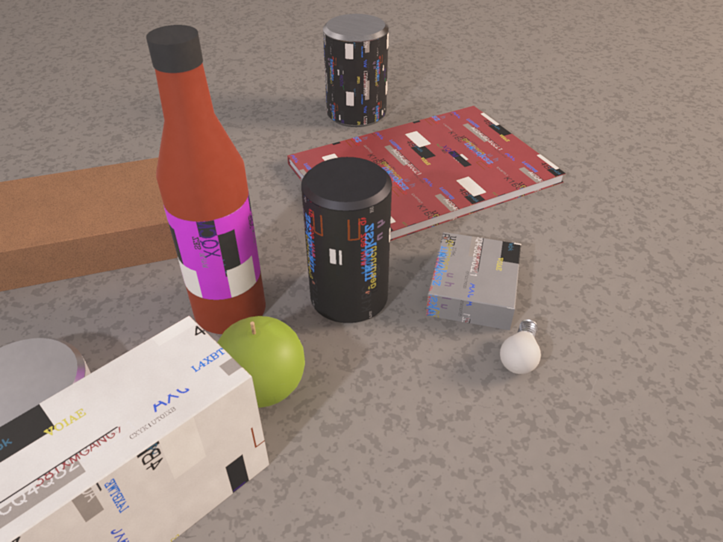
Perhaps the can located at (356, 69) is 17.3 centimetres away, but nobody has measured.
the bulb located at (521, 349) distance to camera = 44.8 centimetres
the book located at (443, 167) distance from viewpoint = 65.4 centimetres
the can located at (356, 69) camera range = 68.7 centimetres
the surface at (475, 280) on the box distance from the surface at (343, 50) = 32.3 centimetres
